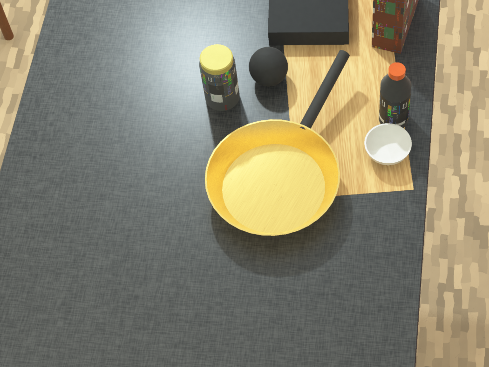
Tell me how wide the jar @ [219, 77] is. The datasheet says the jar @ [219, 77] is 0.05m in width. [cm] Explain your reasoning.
Physical size = 5.0 cm (given)
No estimate is needed, so the answer is 5.0 cm.
